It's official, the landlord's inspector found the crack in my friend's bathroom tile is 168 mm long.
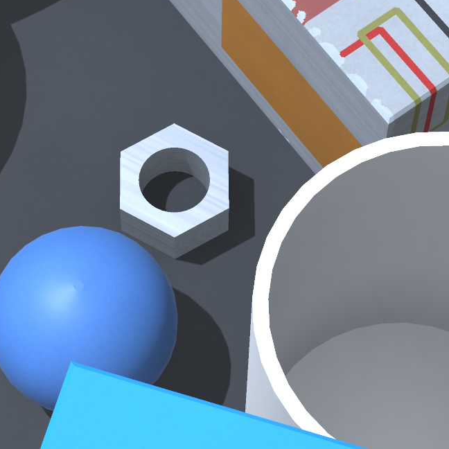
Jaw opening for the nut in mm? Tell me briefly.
26 mm wide.
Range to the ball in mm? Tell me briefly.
Approximately 475 mm.
